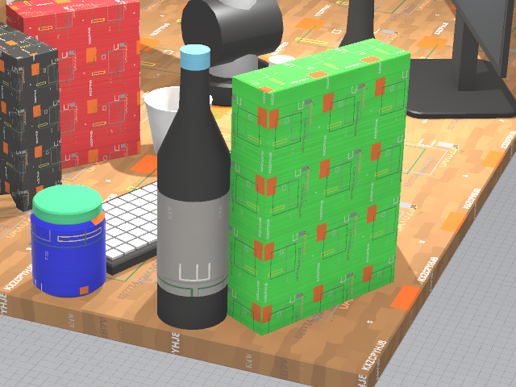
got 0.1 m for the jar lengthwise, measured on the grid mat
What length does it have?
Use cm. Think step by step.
Actual size = 10.0 cm, as given
So the length is 10.0 cm.
